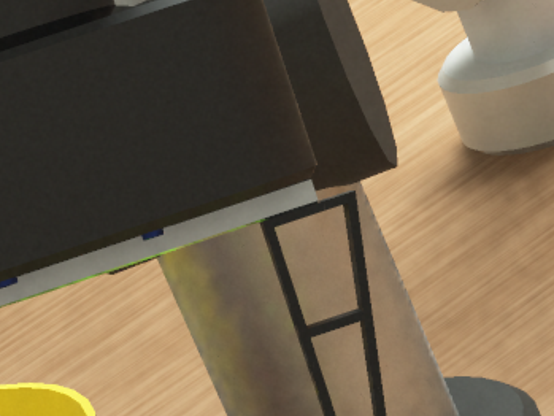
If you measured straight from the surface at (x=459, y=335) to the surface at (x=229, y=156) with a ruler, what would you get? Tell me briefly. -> ~55.1 centimetres
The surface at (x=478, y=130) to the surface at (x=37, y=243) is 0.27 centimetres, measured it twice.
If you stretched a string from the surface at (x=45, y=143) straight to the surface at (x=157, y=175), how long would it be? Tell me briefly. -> About 2.6 centimetres apart.
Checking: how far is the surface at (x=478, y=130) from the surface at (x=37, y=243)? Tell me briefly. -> Roughly 71 centimetres. The 0.27 centimetres figure must have the wrong number or unit.
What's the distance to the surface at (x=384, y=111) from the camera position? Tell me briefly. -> About 115 centimetres.
